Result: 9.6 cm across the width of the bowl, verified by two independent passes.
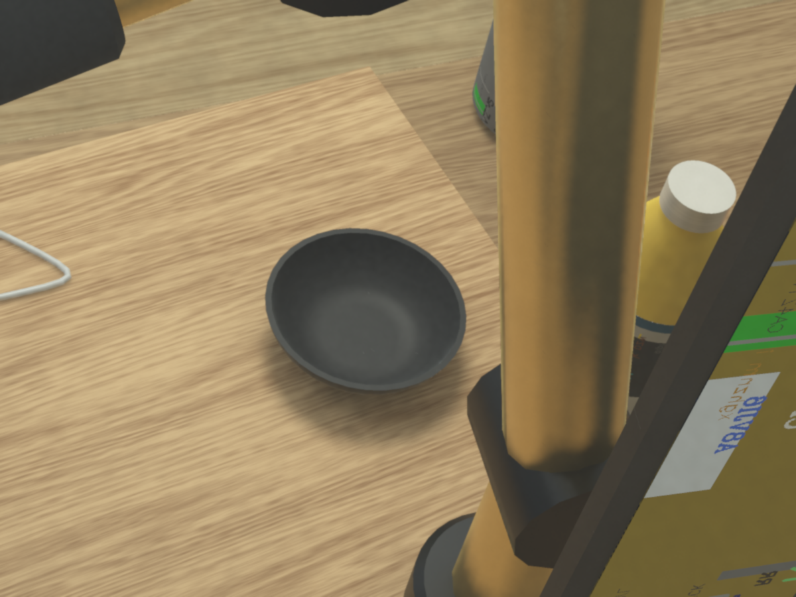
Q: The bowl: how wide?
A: 9.6 cm
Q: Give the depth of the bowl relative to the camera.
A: The camera is 84.7 cm from the bowl.
